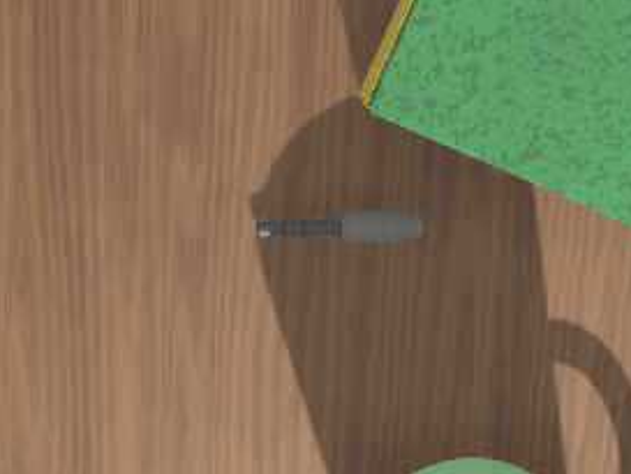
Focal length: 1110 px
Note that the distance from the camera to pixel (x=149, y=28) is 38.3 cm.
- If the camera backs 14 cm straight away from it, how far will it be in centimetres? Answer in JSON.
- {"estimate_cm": 52.3}
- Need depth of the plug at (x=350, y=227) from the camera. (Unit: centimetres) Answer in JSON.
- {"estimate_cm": 39.1}
